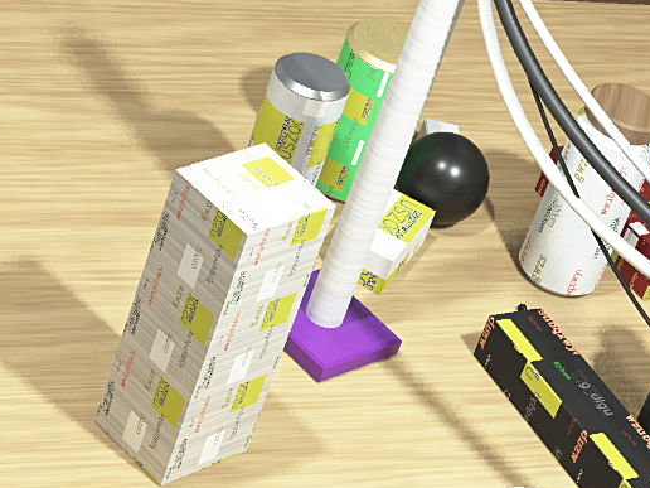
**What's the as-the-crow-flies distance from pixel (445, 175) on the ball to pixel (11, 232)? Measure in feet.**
about 1 foot

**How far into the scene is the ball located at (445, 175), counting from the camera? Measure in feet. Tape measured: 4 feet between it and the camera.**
4 feet

